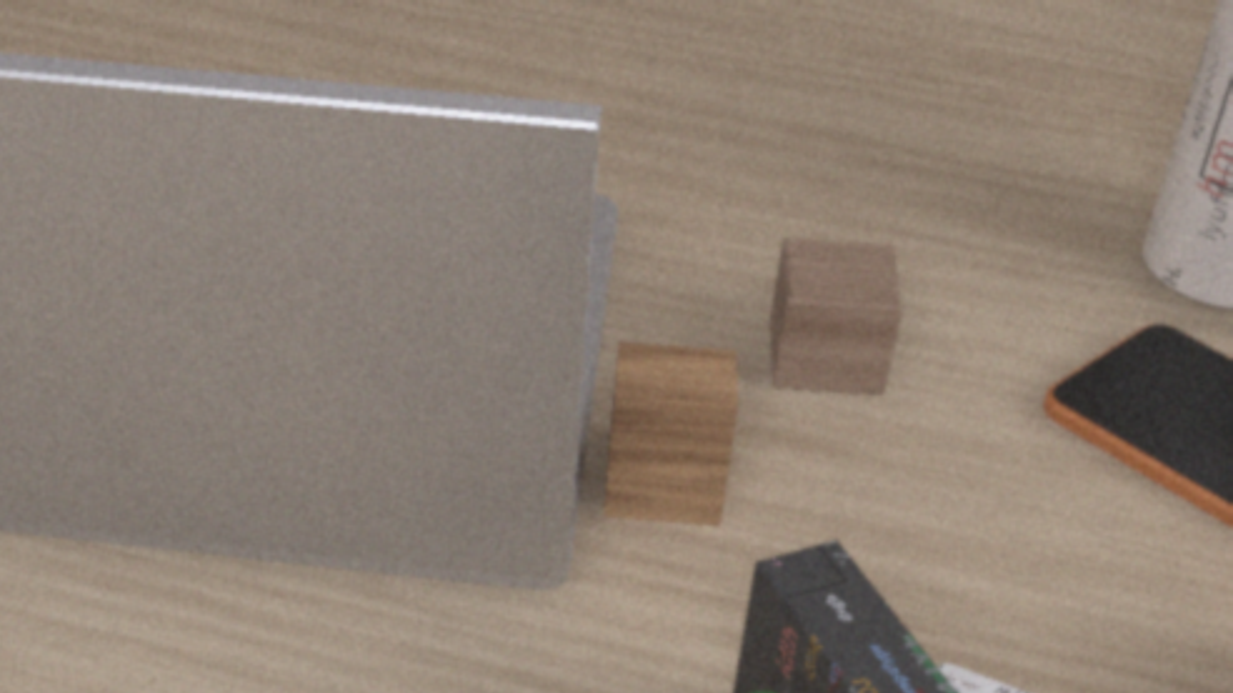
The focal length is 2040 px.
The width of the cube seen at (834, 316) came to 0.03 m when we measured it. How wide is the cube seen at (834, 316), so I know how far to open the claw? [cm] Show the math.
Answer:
Physical size: about 3.0 cm, as given
No estimate is needed, so the answer is 3.0 cm.
